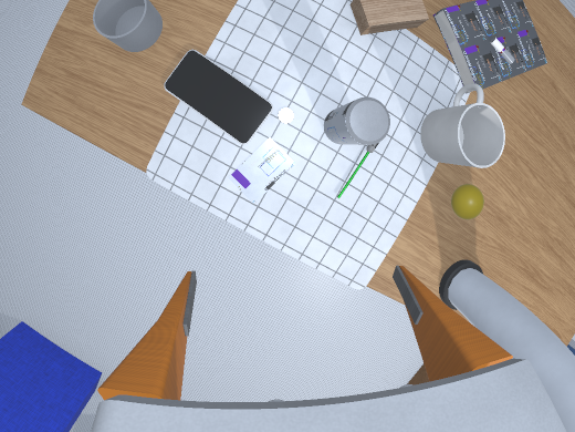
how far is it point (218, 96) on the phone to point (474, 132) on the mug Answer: 15.6 inches.
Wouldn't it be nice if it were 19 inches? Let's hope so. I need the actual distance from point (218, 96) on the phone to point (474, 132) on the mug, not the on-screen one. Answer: 15.6 inches.
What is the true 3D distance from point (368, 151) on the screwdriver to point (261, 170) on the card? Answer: 6.3 inches.
